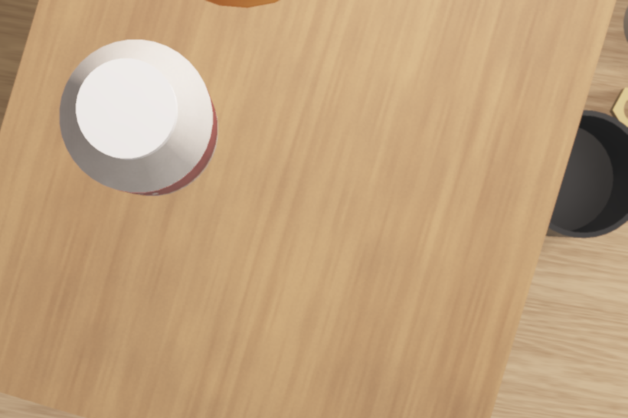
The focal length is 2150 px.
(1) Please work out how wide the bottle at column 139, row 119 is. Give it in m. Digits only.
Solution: 0.054
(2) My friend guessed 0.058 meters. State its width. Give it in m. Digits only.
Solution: 0.054
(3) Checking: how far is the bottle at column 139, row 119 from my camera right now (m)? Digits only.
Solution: 0.646
